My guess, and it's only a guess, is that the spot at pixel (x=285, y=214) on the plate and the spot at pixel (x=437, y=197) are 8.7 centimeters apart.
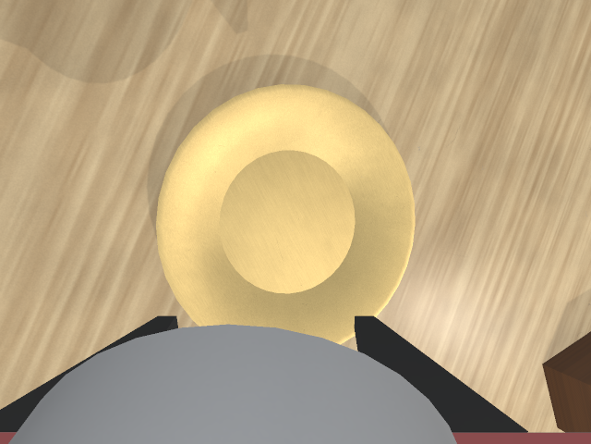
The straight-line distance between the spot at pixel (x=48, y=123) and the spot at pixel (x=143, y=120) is 4.2 centimeters.
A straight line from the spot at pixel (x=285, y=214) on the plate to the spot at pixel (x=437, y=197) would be 10.8 centimeters long.
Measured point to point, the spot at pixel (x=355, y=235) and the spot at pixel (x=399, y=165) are 4.8 centimeters apart.
